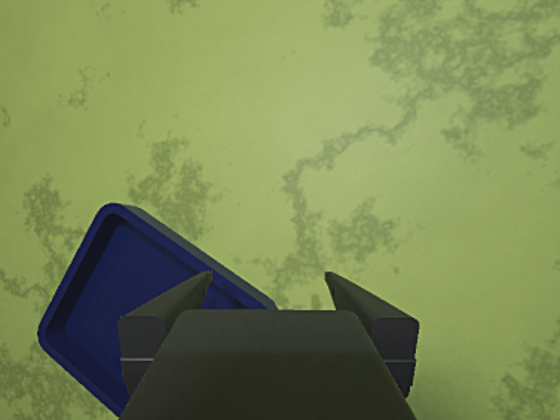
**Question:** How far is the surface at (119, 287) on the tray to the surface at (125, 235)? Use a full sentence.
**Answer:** As the crow flies, the surface at (119, 287) on the tray to the surface at (125, 235) is 41 mm.

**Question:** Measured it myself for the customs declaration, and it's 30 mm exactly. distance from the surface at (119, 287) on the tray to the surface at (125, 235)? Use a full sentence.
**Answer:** Going straight from the surface at (119, 287) on the tray to the surface at (125, 235) covers 30 mm.

